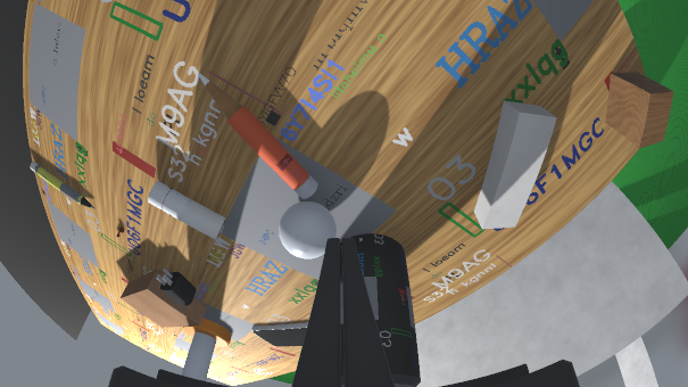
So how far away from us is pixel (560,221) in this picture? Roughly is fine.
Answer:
Somewhere near 21 centimeters.
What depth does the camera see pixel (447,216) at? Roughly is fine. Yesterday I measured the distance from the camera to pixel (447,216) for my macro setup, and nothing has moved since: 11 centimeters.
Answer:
The stated value is 11 centimeters.
